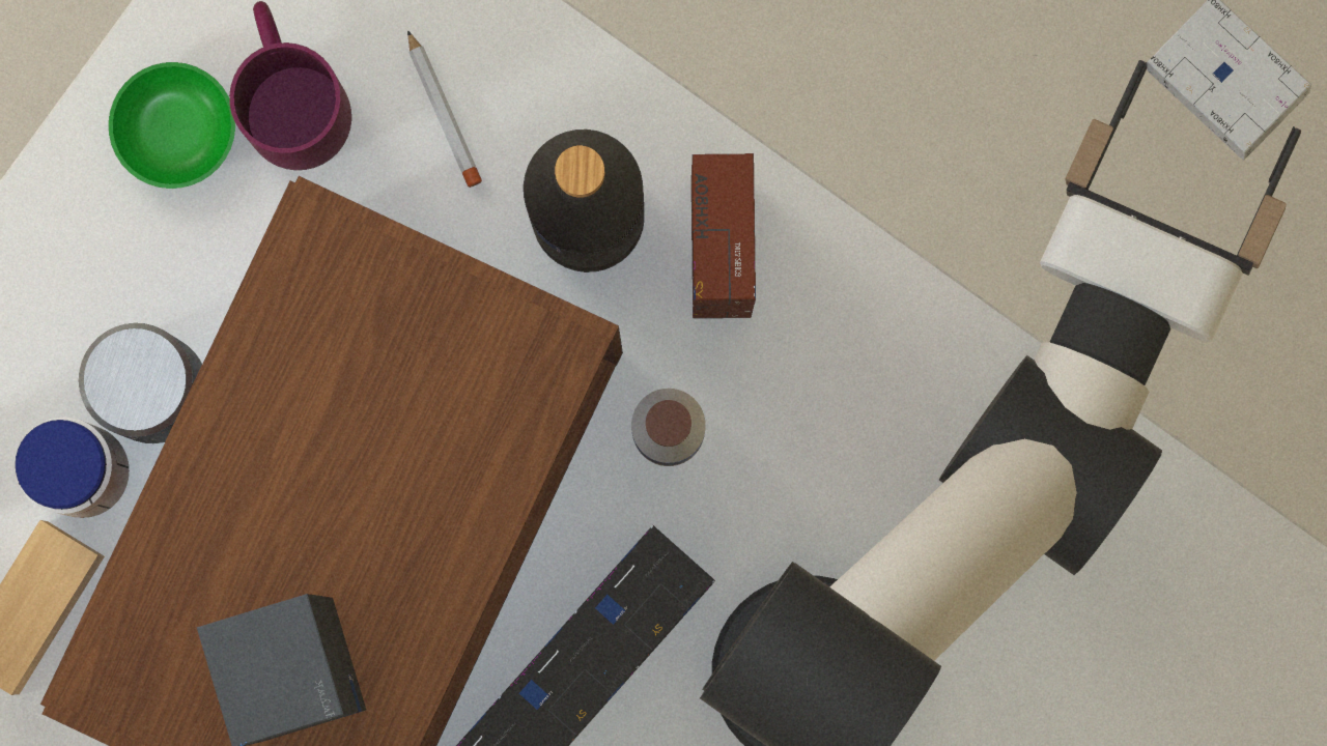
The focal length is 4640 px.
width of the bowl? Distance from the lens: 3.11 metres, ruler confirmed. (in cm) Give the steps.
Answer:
Distance from the camera ≈ 311.0 cm (given)
Opposite edges: (110, 140), (231, 111)
Size in the image = √((231 - 110)² + (140 - 111)²) = 124 px
Physical size = distance from the camera × size in the image / focal length = 311.0 × 124 / 4640 = 8.3 cm
